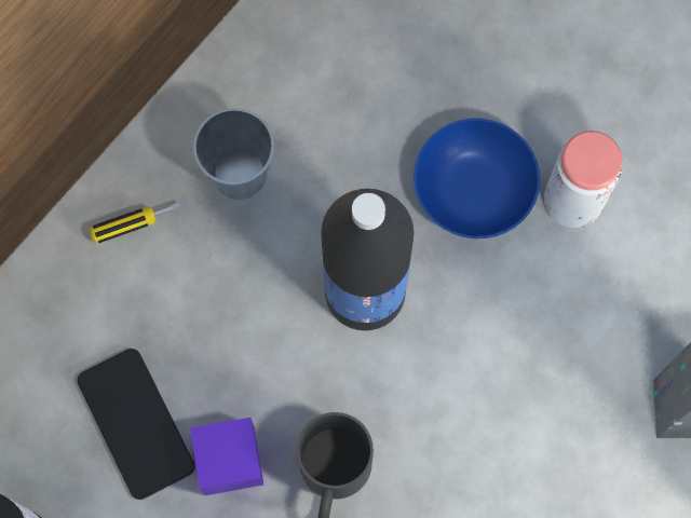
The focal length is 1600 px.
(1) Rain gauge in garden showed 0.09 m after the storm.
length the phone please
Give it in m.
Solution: Approx. 0.15 m
